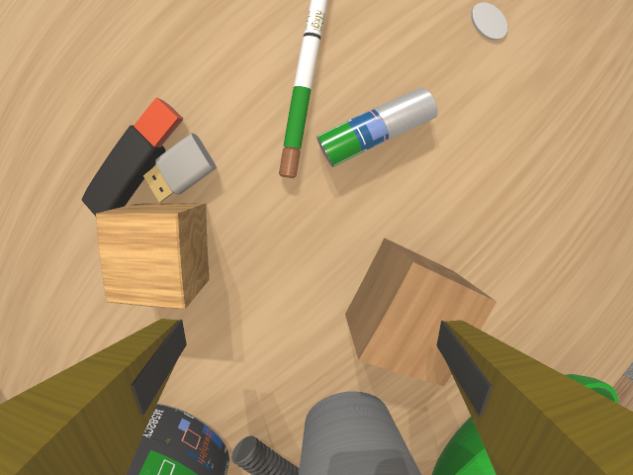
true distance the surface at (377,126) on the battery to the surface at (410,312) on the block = 7 cm
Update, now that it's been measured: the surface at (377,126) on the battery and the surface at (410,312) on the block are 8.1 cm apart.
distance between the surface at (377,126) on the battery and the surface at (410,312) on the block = 8.1 cm
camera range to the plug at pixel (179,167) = 14.1 cm
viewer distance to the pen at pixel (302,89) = 14 cm
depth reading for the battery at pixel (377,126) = 13.7 cm
